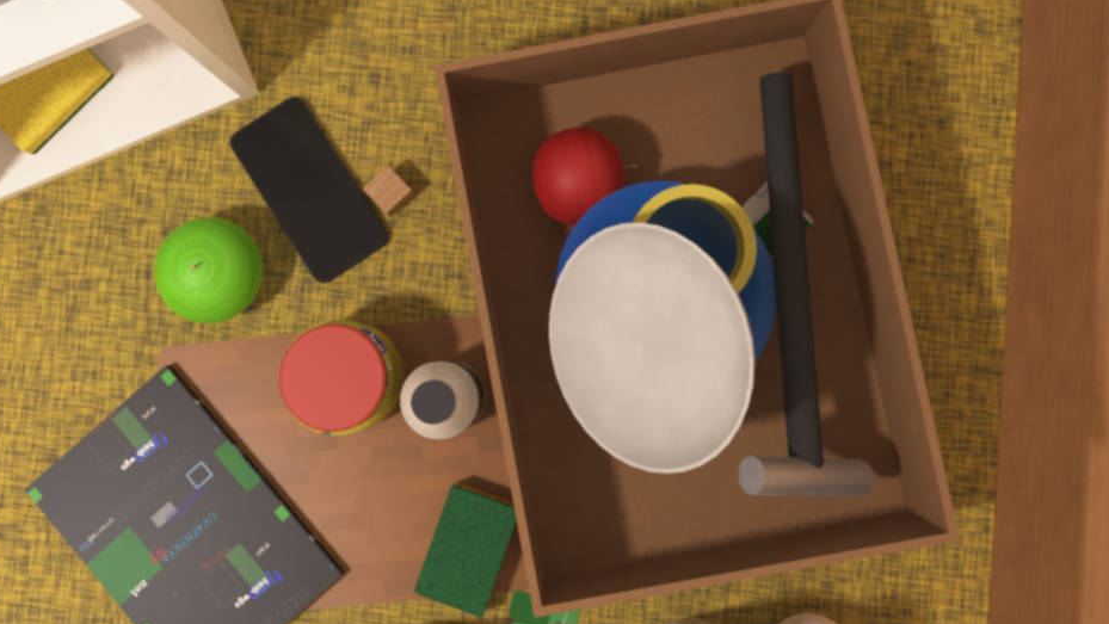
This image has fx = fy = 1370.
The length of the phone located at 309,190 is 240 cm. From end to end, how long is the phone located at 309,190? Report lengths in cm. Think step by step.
240 cm can't be right, so I'll go by the picture.
Depth ≈ 111.0 cm
Edges: (261, 116), (356, 264)
Span in the image = √((356 − 261)² + (264 − 116)²) = 176 px
Physical span = depth × span in the image / focal length = 111.0 × 176 / 1370 = 14.3 cm
